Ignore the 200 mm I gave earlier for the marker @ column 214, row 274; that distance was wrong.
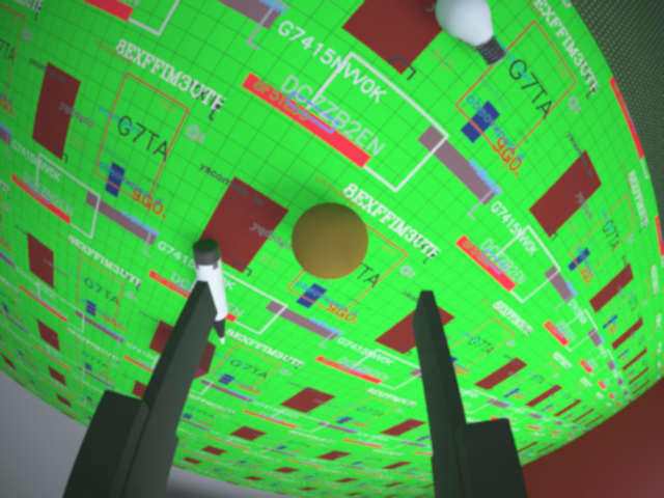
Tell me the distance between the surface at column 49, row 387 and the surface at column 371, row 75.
~712 mm
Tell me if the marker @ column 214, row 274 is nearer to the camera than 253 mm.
yes
